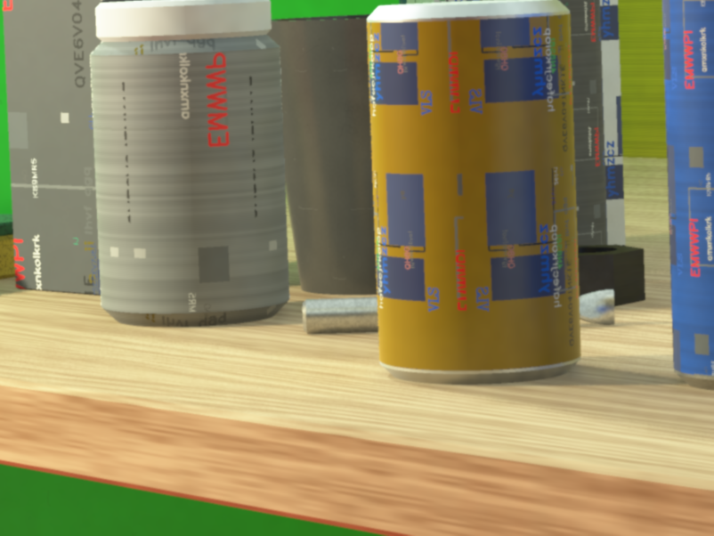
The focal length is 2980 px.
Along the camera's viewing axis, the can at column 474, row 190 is 0.95 m out.
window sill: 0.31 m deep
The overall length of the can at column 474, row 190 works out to 0.12 m.
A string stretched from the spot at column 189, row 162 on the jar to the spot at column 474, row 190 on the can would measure 0.21 m.
